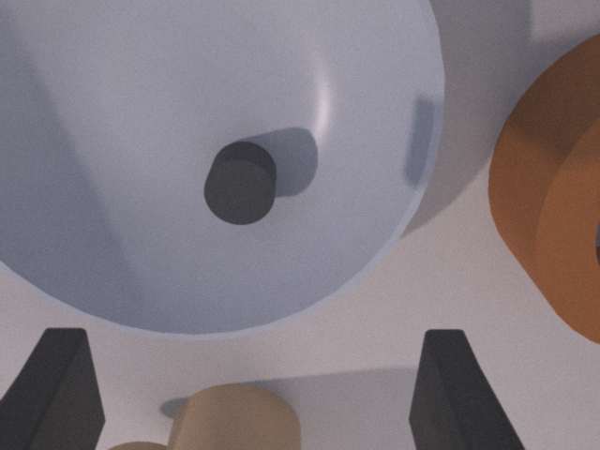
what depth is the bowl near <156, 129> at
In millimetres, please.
201
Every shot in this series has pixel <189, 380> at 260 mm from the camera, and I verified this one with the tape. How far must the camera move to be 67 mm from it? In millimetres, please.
193
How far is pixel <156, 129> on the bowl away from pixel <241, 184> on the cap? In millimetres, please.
42
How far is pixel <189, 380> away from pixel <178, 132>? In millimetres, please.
128
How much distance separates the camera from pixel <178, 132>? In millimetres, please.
198
